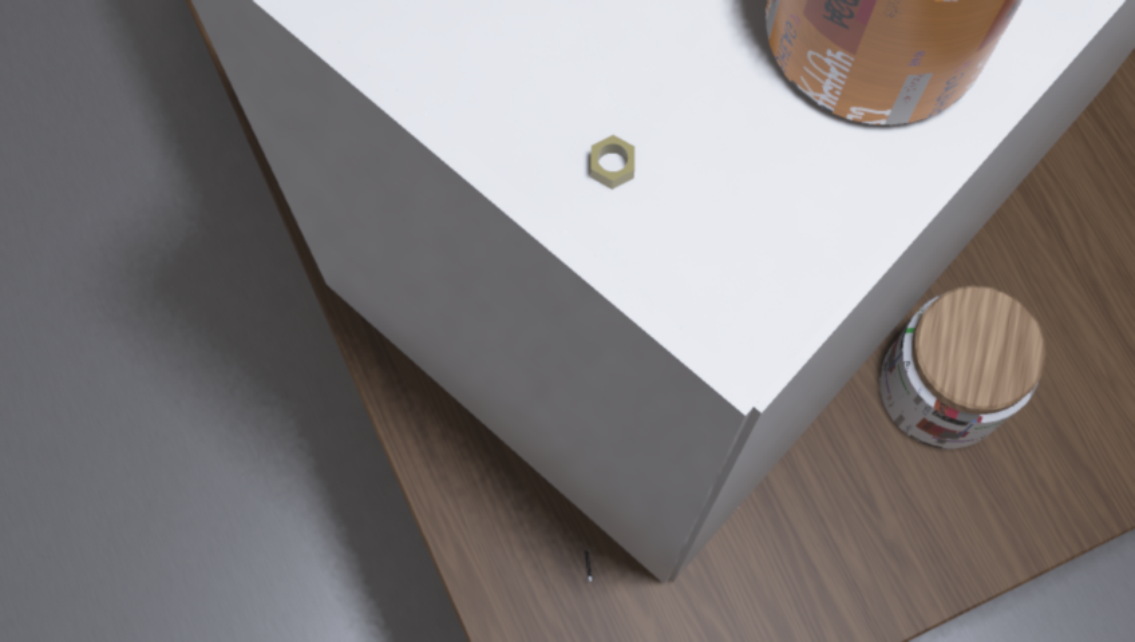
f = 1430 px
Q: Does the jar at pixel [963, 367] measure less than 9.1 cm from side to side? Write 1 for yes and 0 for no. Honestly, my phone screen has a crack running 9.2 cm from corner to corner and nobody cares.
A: 0
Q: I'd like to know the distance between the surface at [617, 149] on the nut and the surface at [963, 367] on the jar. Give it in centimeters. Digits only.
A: 40.8
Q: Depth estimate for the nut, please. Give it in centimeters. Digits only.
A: 52.6
